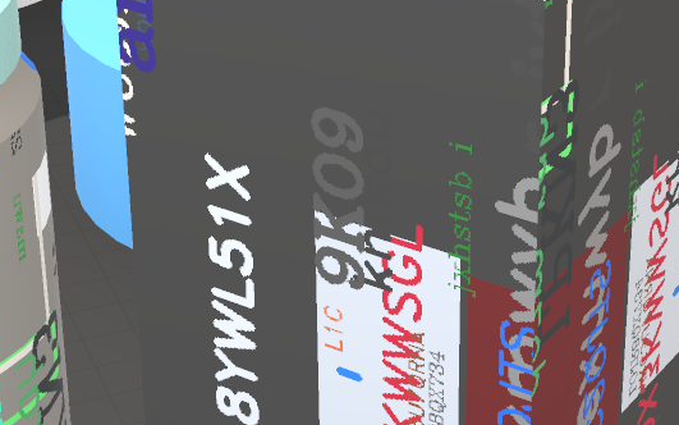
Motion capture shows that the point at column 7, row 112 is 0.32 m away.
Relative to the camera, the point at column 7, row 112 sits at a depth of 0.32 m.
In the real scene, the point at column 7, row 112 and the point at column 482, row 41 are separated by 0.106 m, point to point.
